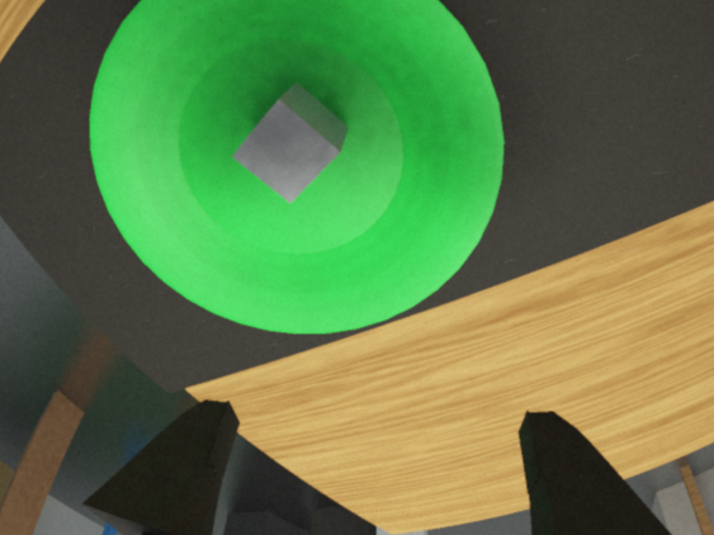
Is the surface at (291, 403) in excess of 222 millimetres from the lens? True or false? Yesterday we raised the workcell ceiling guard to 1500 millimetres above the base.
true
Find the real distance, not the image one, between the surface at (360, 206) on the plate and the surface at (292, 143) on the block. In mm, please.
around 55 millimetres
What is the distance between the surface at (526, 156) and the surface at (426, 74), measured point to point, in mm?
around 62 millimetres
